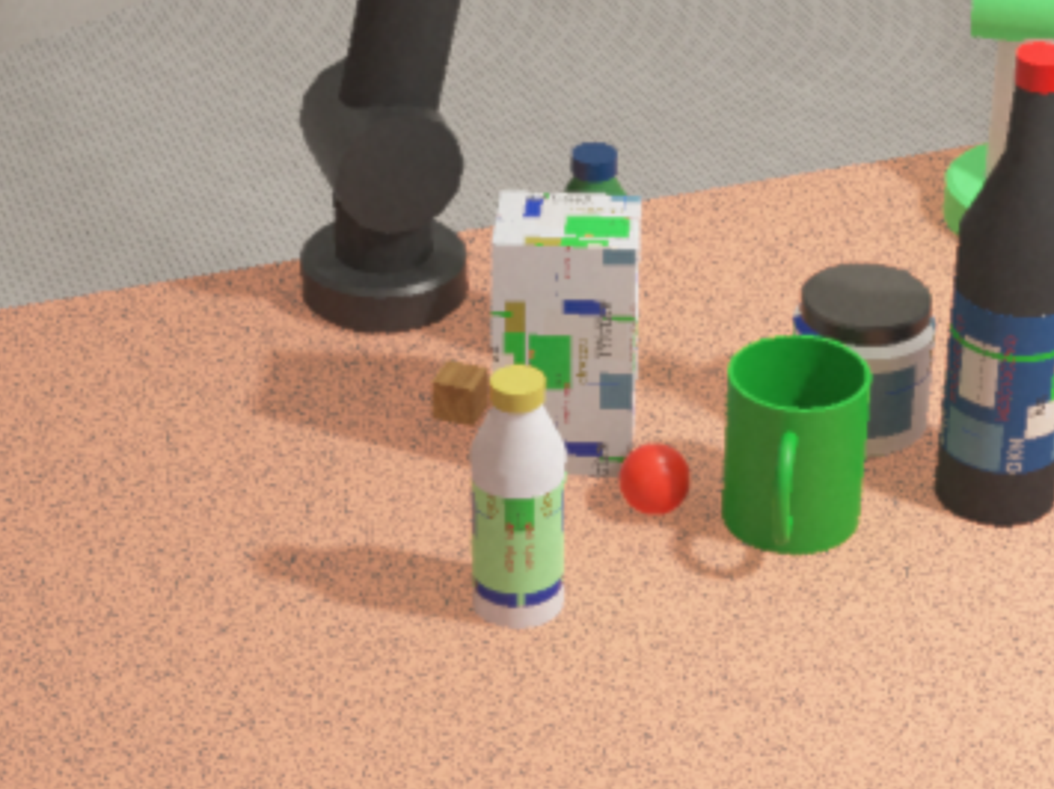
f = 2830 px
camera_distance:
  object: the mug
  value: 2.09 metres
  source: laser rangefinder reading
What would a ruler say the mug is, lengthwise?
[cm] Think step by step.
Depth = 209.0 cm (given)
Endpoints: (790, 553), (800, 337)
Size in the image = sqrt((800 - 790)**2 + (553 - 337)**2) = 216 px
True size = depth * size in the image / focal length = 209.0 * 216 / 2830 = 16.0 cm
